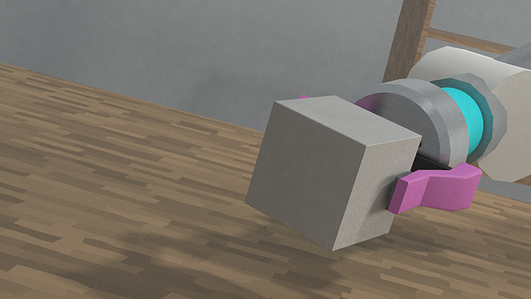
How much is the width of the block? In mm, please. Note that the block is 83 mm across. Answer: 83
